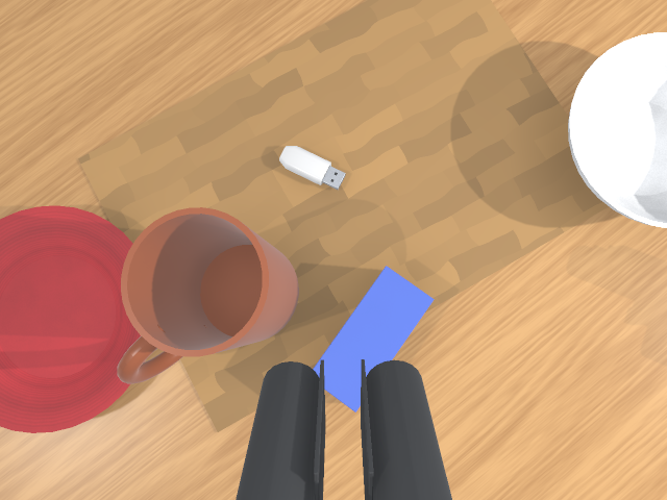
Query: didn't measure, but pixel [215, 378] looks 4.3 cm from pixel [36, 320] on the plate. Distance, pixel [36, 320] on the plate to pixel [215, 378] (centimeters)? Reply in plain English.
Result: Approximately 12.7 cm.
